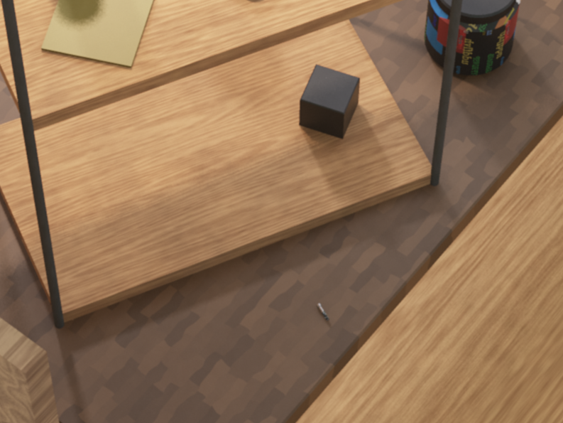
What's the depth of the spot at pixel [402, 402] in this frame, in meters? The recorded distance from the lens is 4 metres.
4 metres
